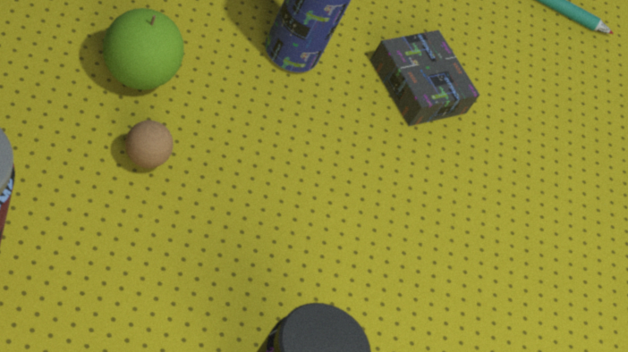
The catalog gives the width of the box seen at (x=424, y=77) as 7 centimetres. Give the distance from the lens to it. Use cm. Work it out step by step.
True size: about 7.0 cm, as given
Edge pixels: (390, 96), (455, 58)
Apparent size = sqrt((455 - 390)^2 + (96 - 58)^2) = 75 px
Focal length: about 1160 px
Distance from the camera = focal length * true size / apparent size = 1160 * 7.0 / 75 = 108.3 cm
